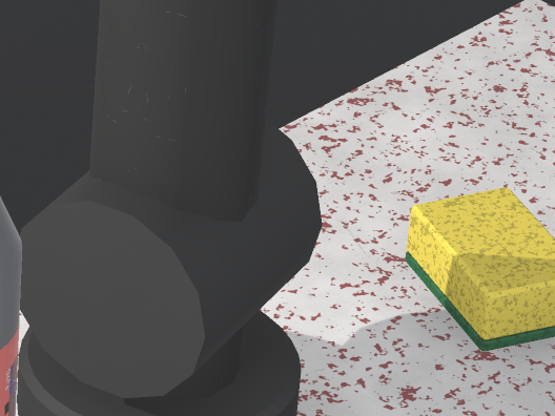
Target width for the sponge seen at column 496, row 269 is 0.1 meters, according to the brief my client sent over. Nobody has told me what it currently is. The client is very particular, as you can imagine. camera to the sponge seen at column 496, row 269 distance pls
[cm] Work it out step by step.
Physical size ≈ 6.4 cm
Opposite edges: (446, 310), (543, 228)
Size in the image = √((543 − 446)² + (310 − 228)²) = 127 px
Focal length ≈ 3560 px
Depth = focal length × physical size / size in the image = 3560 × 6.4 / 127 = 179.4 cm
